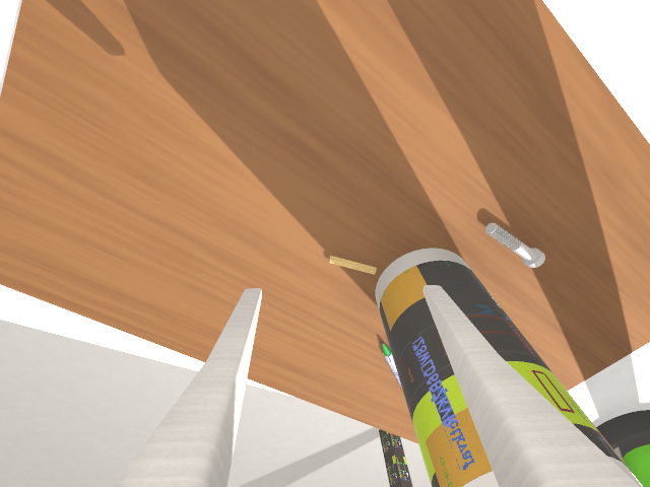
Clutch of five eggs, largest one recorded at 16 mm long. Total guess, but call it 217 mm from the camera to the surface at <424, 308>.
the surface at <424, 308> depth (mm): 168
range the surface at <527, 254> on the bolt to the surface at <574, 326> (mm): 108
